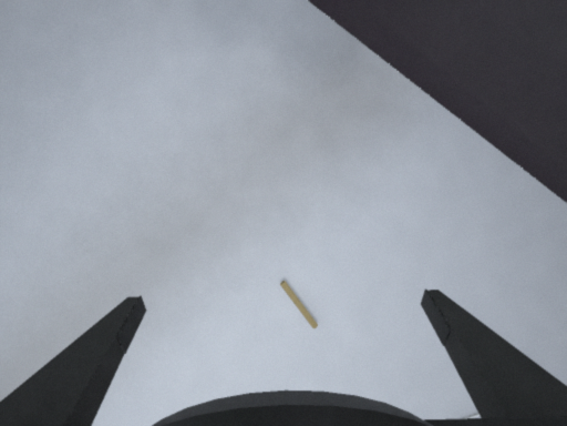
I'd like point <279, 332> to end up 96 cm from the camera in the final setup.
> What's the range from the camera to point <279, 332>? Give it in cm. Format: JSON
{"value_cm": 32}
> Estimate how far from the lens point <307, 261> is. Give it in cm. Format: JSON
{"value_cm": 32.1}
